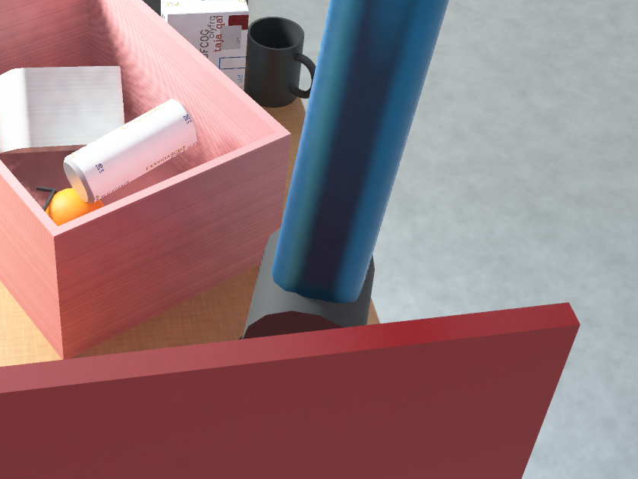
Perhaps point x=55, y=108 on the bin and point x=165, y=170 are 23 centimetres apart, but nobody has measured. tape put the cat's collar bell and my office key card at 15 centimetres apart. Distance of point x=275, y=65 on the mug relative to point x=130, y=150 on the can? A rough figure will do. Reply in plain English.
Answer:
Somewhere around 29 centimetres.
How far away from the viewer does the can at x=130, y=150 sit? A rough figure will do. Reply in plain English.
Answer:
Its depth is about 117 centimetres.
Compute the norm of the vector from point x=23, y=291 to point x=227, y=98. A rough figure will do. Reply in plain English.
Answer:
Approximately 28 centimetres.
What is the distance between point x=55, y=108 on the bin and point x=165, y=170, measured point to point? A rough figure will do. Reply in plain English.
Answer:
They're about 17 centimetres apart.
